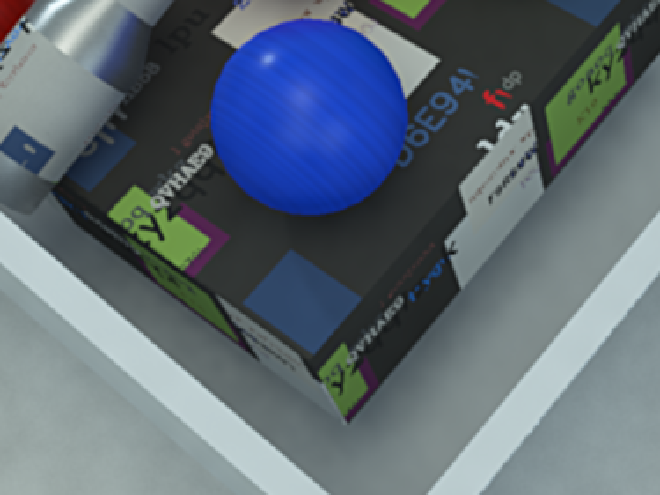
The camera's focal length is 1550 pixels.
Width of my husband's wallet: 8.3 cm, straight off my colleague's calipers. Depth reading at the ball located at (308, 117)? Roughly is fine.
48 cm
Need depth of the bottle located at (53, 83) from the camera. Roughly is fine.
53 cm
